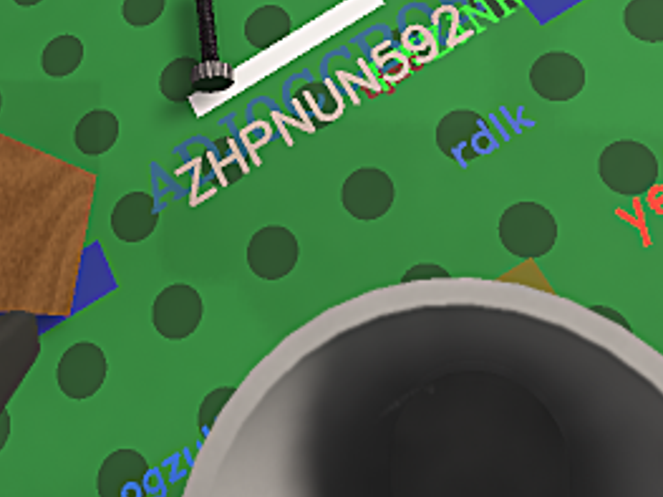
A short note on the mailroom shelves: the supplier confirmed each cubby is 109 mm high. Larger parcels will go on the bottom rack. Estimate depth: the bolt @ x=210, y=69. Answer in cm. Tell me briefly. It's about 18.8cm away.
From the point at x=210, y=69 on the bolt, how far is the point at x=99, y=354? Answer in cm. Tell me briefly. My estimate is 8.3cm.
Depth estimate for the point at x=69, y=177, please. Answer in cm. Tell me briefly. I'd say 19cm.
